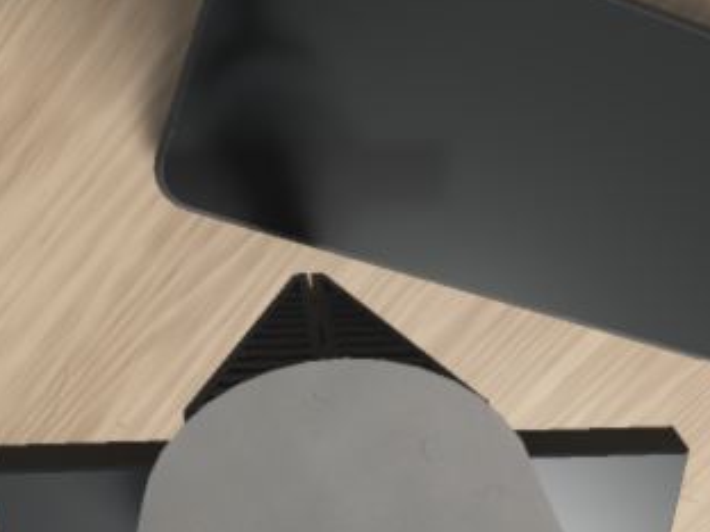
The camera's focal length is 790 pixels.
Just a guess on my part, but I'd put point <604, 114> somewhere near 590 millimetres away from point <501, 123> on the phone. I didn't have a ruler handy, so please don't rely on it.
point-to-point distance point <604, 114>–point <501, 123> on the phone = 22 millimetres
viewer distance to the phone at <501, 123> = 169 millimetres
